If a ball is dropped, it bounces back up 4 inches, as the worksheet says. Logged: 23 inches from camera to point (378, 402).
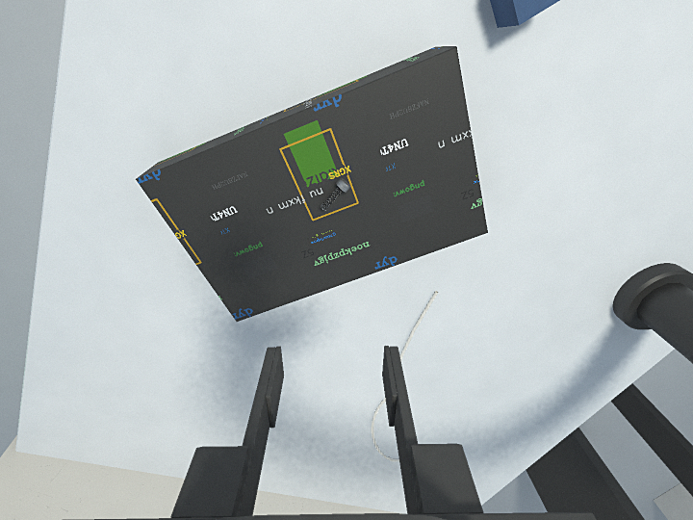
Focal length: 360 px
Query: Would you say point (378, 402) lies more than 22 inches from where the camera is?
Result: yes
